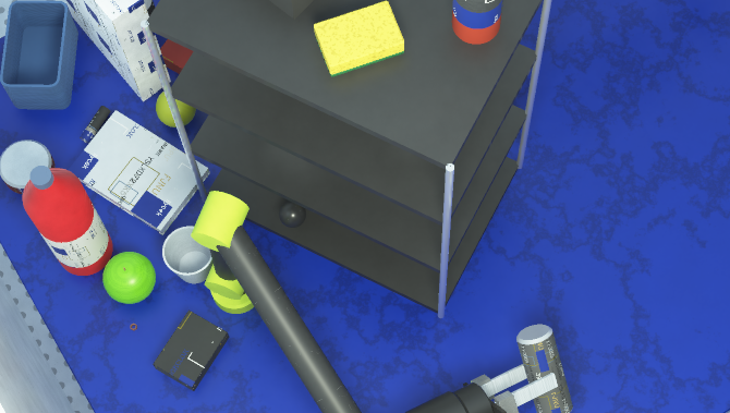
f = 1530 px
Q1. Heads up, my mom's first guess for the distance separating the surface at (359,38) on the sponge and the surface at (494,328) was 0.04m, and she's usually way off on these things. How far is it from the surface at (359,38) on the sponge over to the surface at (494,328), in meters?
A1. 0.68

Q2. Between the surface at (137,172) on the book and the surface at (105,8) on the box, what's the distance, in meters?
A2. 0.3

